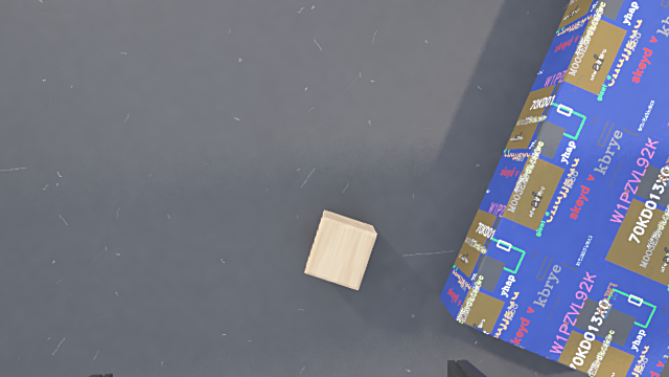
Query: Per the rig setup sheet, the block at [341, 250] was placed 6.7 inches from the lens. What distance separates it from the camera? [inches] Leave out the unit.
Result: 6.7
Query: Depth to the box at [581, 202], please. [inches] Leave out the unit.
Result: 6.5
